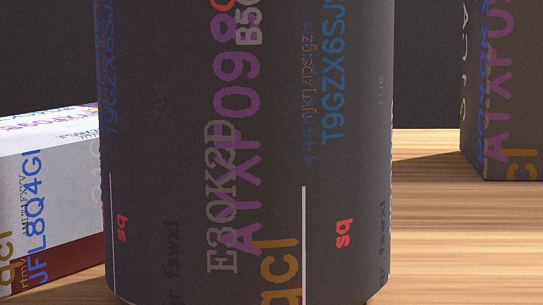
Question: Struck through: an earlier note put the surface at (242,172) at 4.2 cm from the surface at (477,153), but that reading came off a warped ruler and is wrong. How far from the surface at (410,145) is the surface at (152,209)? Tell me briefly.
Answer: approx 25.4 cm

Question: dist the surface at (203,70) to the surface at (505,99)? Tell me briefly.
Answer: About 19.3 cm, straight-line.

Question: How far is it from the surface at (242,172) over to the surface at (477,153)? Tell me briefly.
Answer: About 19.9 cm apart.

